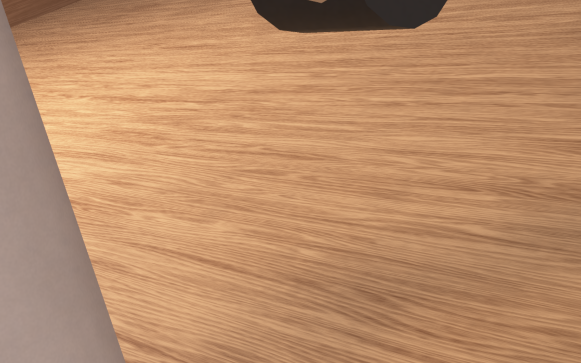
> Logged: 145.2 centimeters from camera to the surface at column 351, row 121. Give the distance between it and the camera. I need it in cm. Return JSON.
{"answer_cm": 145.2}
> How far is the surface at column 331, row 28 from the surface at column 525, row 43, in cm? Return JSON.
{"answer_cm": 107.5}
